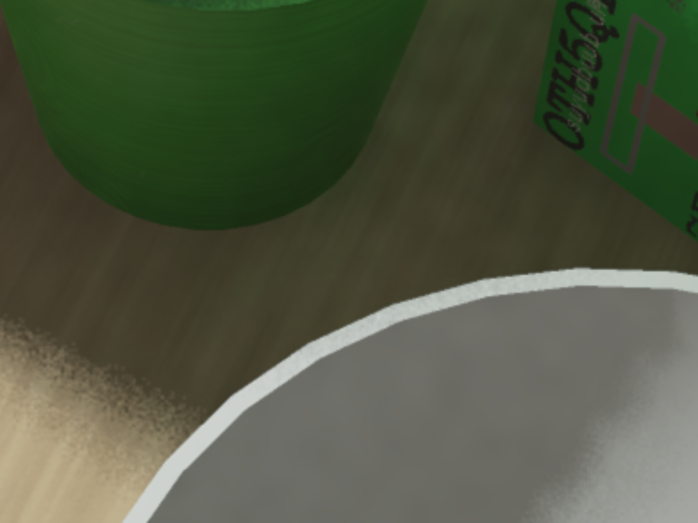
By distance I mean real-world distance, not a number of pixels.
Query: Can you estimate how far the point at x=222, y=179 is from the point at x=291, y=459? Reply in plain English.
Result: The segment joining the point at x=291, y=459 and the point at x=222, y=179 has a length of 62 mm.
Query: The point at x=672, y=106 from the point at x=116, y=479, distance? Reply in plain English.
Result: Going straight from the point at x=672, y=106 to the point at x=116, y=479 covers 109 mm.
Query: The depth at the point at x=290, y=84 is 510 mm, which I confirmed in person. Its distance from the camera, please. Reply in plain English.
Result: The distance from the camera to the point at x=290, y=84 is 510 mm.
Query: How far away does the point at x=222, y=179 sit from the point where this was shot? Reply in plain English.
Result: The range from the camera to the point at x=222, y=179 is 539 mm.
